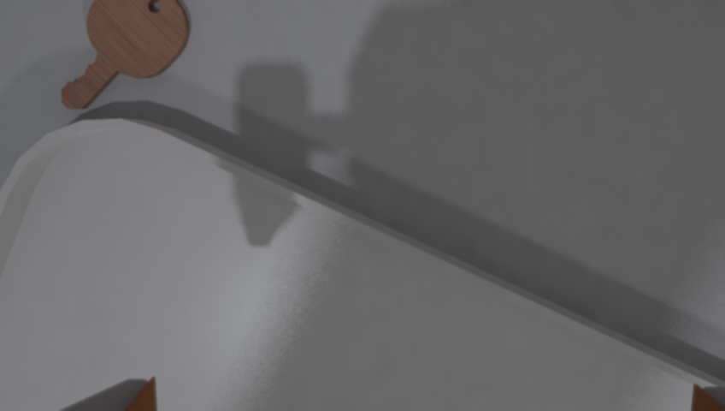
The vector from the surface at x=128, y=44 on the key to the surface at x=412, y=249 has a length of 102 mm.
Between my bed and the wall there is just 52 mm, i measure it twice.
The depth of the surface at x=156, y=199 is 172 mm.
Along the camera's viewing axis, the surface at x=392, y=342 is 177 mm out.
